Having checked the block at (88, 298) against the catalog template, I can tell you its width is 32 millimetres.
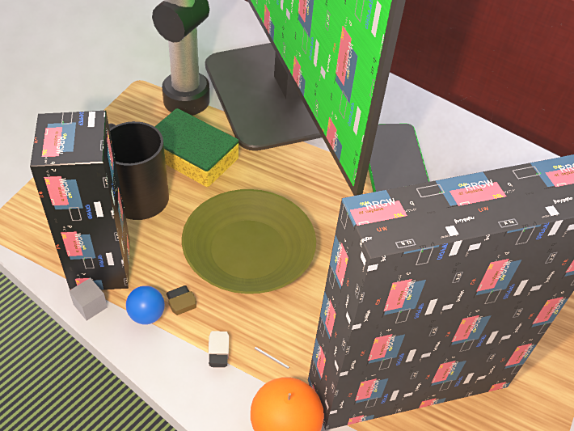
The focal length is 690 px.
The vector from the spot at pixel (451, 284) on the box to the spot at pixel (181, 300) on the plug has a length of 333 millimetres.
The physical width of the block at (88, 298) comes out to 32 millimetres.
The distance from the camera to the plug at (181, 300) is 764 millimetres.
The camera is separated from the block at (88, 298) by 746 millimetres.
